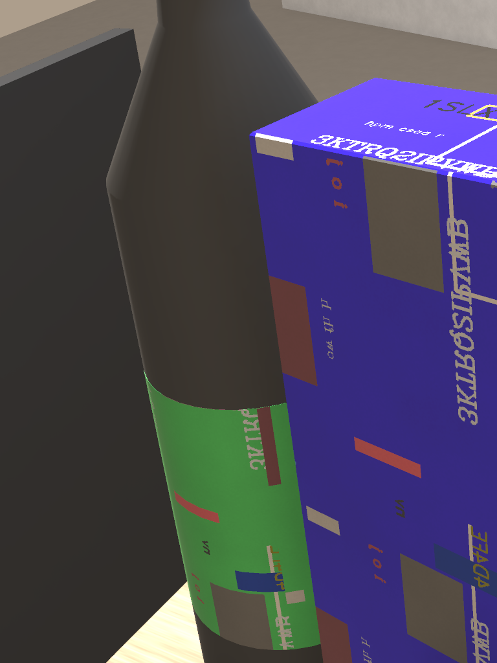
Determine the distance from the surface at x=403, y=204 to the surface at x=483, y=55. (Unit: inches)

175 inches.

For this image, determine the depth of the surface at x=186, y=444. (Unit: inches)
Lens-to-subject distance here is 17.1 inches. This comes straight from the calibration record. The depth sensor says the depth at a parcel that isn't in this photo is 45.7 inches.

17.1 inches.

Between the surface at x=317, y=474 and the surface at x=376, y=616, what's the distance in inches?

2.1 inches.

